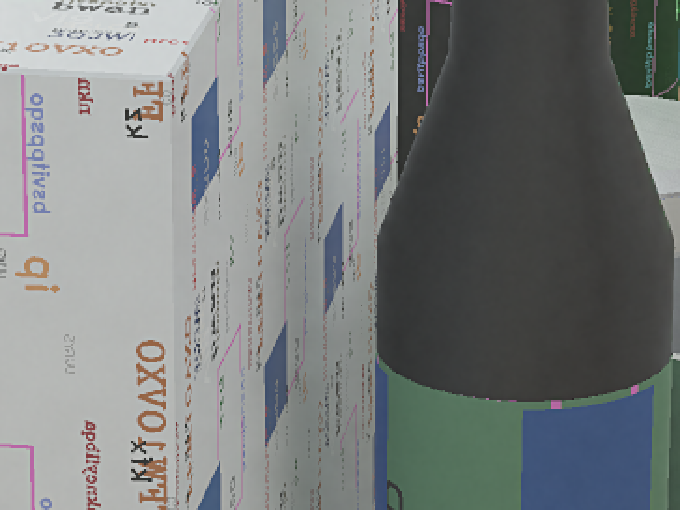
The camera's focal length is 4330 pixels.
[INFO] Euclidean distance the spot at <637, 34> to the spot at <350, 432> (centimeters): 24
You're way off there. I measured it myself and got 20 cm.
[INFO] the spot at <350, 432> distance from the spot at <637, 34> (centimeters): 20
